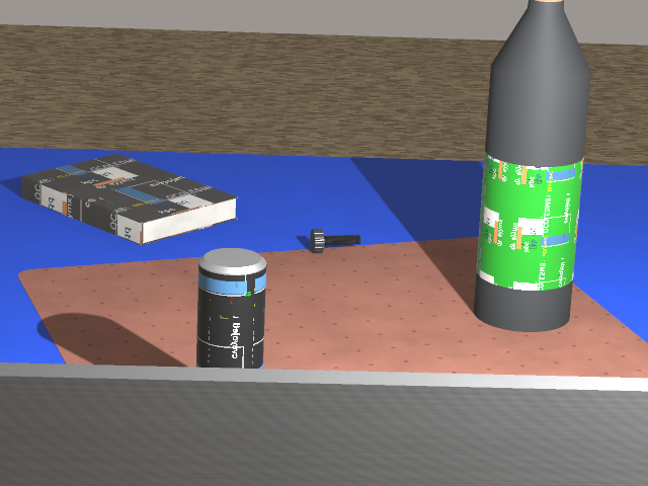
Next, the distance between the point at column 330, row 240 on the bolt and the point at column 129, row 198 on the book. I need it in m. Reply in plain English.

About 0.22 m, straight-line.

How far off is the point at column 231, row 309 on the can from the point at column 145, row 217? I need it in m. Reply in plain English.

Roughly 0.46 m.

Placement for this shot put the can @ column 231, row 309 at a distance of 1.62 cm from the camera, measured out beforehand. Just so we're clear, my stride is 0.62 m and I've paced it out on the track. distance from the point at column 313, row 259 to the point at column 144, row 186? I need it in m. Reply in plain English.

About 0.22 m, straight-line.

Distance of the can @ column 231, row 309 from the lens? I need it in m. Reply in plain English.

About 1.62 m, going by the photo. Is 1.62 cm a typo?

